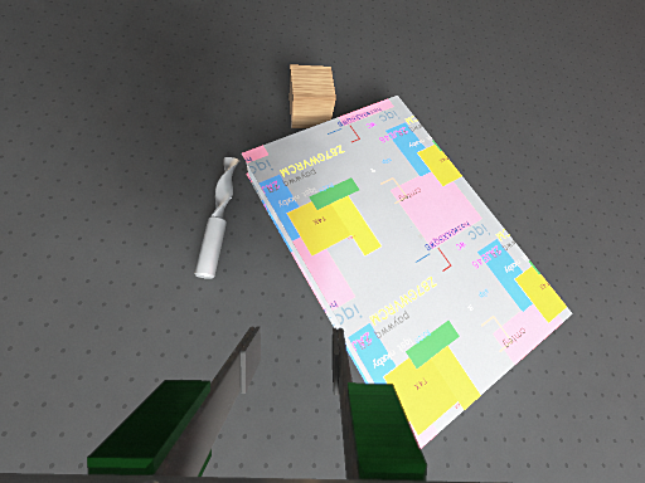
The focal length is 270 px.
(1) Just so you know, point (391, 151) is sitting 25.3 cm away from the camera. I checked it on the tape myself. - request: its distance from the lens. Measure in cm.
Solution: 25.3 cm
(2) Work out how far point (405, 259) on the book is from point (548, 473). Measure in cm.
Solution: about 20 cm
